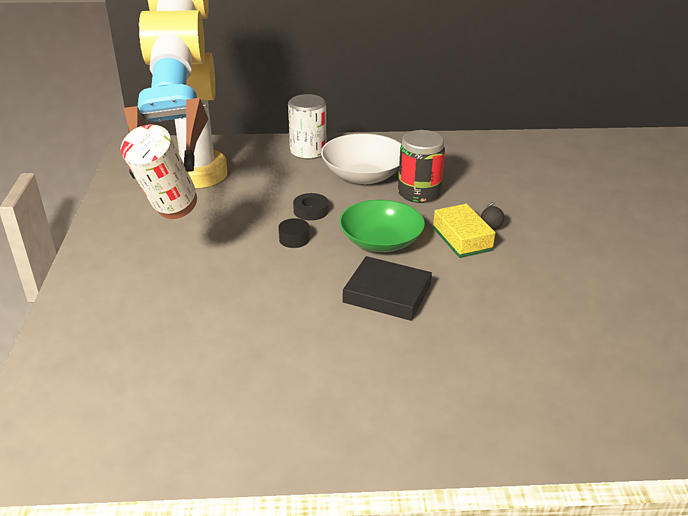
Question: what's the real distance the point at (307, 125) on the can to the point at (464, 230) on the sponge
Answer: About 41cm.

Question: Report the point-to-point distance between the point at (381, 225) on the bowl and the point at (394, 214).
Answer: About 2.8cm.

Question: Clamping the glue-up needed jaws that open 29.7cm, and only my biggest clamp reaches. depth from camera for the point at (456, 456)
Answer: About 83.6cm.

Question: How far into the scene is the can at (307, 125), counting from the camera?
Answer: About 139.2cm.

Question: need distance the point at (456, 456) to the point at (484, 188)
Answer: About 63.8cm.

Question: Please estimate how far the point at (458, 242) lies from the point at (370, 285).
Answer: About 18.3cm.

